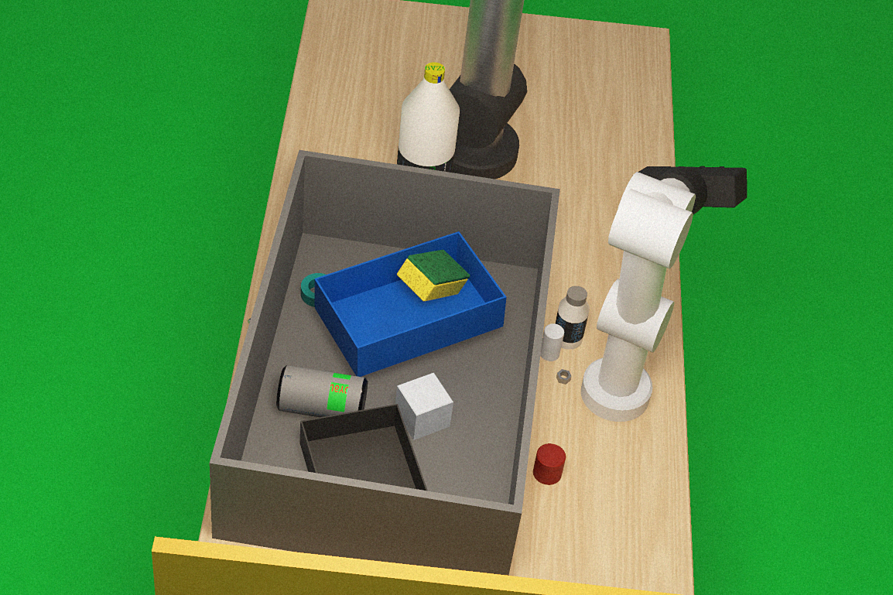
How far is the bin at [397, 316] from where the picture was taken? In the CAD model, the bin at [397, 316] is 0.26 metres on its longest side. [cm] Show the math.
Real span ≈ 26.0 cm, as given
Endpoints: (329, 330), (489, 274)
Span in pixels = √((489 - 329)² + (330 - 274)²) = 170 px
Focal length ≈ 1620 px
Distance = focal length × real span / span in pixels = 1620 × 26.0 / 170 = 247.8 cm
